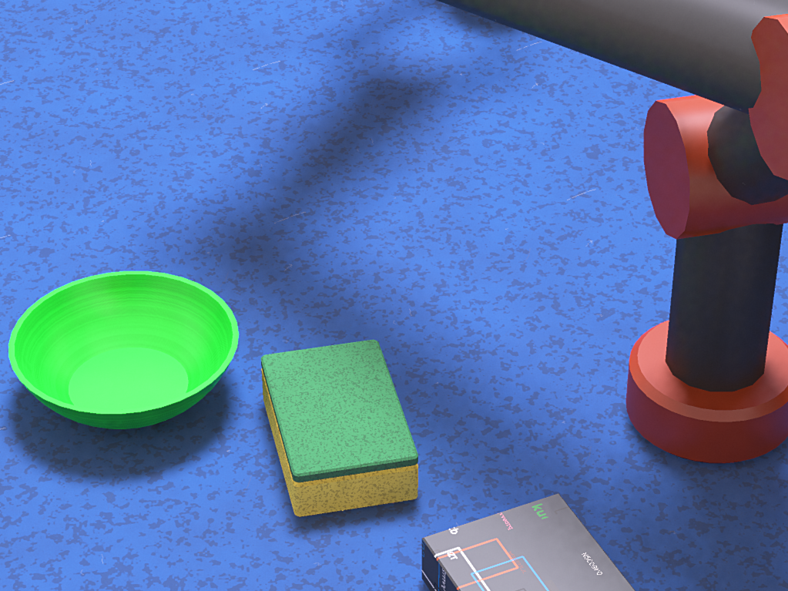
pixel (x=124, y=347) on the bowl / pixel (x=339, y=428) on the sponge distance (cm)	15.5
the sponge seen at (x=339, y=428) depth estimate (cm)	106.3
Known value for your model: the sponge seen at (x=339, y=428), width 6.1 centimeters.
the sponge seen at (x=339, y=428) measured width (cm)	6.1
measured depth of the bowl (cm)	106.9
